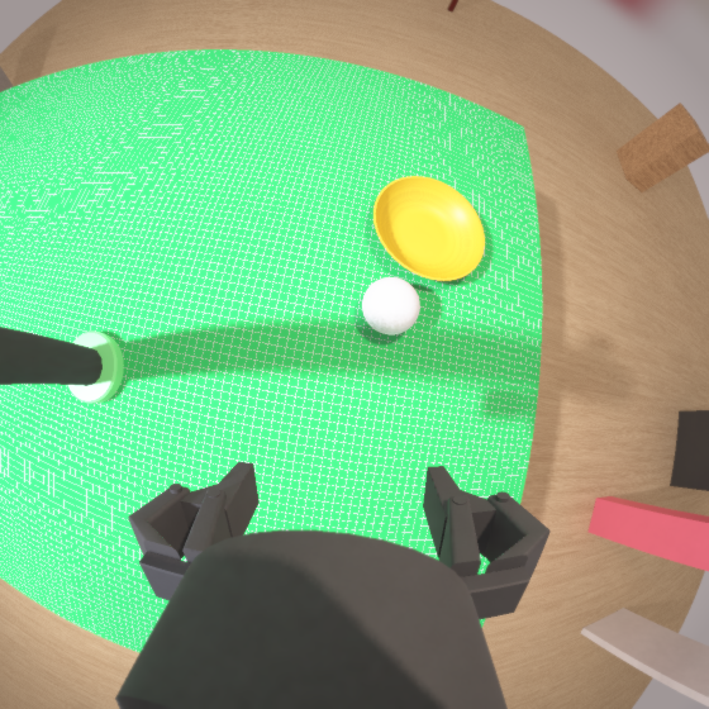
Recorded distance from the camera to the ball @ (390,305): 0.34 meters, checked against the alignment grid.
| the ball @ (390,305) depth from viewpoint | 0.34 meters |
